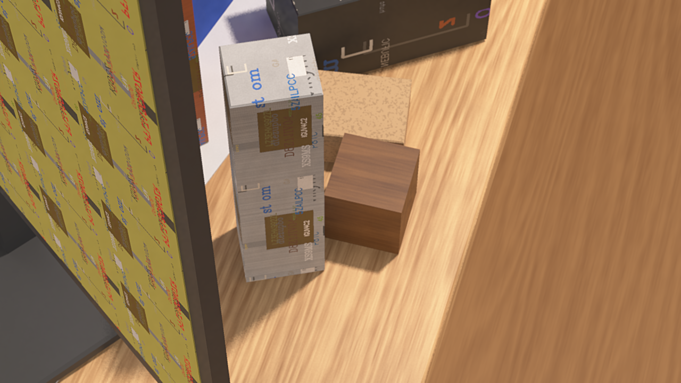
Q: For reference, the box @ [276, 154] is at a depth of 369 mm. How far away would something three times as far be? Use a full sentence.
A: That comes to 1107 mm.
